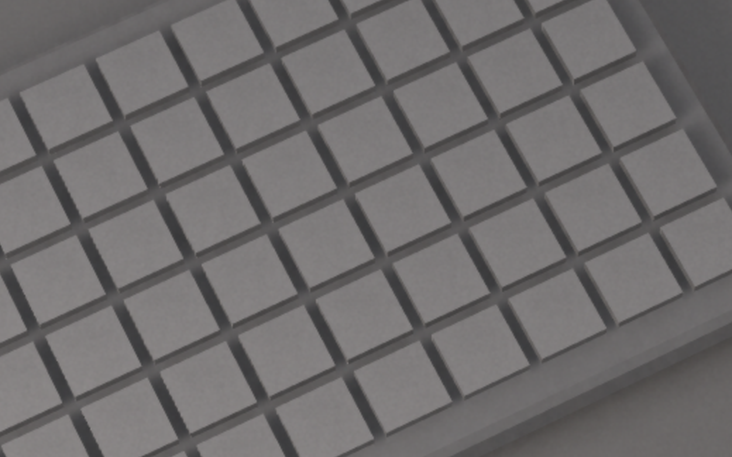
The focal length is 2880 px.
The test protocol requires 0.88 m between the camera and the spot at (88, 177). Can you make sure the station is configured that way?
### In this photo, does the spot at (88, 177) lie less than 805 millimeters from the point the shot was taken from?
Yes.

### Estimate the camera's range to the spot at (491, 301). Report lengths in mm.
638 millimeters.

